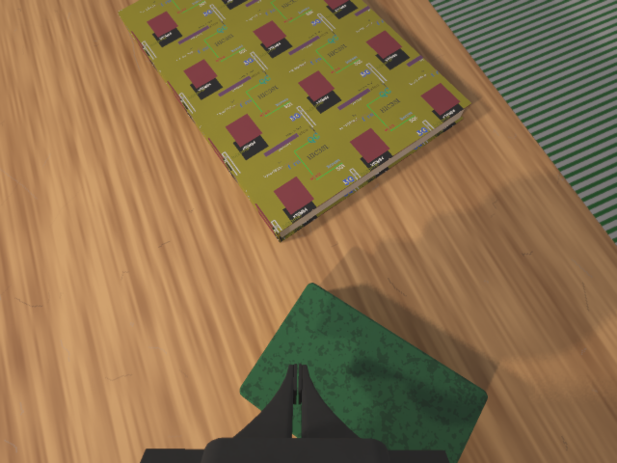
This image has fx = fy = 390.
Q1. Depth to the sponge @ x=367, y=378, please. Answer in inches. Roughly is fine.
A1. about 7 in

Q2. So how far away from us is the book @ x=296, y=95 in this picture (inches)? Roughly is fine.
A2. about 10 in

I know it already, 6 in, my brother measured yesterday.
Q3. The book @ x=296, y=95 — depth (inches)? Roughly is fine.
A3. 6 in

